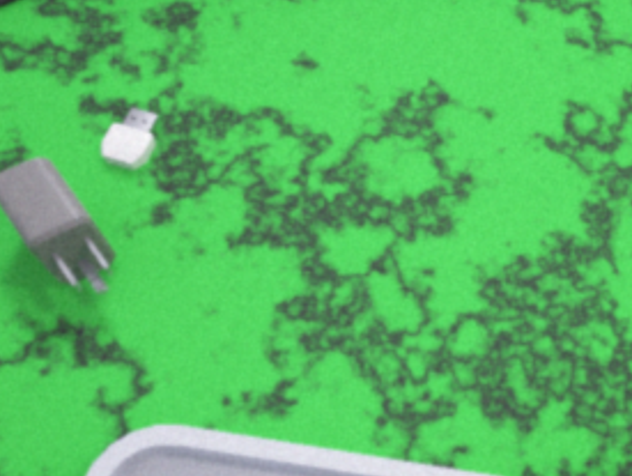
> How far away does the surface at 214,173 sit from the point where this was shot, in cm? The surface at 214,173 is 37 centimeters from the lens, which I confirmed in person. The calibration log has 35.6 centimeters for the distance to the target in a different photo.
37 centimeters
